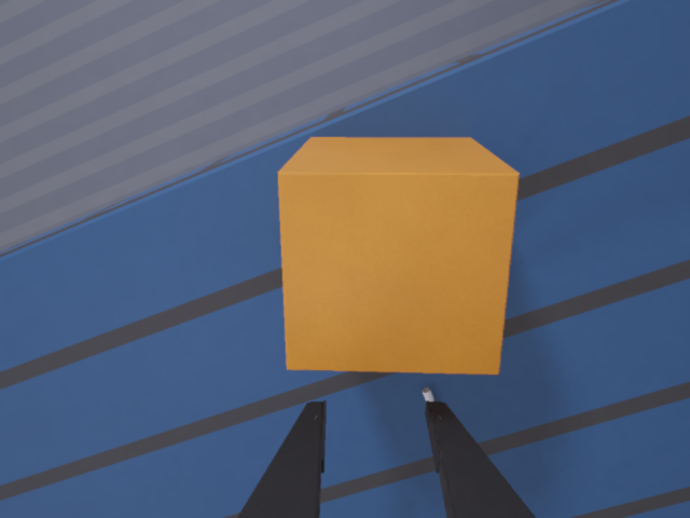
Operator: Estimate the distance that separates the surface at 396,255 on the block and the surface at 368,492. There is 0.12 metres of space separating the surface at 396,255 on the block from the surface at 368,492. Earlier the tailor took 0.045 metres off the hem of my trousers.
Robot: Measured in 3D, the distance from the surface at 396,255 on the block to the surface at 368,492 is 0.12 metres.
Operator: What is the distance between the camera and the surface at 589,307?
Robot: The z-distance from the camera to the surface at 589,307 is 0.165 metres.
